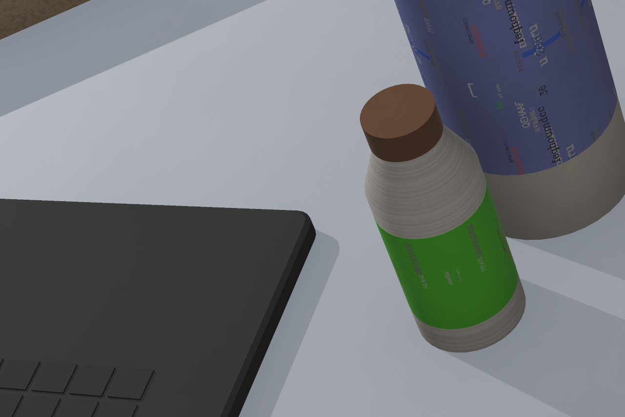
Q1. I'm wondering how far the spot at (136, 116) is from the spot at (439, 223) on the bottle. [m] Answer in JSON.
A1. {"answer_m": 0.267}

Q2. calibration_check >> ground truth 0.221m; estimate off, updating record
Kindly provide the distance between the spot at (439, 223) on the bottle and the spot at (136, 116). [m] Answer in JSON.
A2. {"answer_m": 0.221}

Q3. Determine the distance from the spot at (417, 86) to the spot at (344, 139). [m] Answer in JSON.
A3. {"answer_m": 0.143}

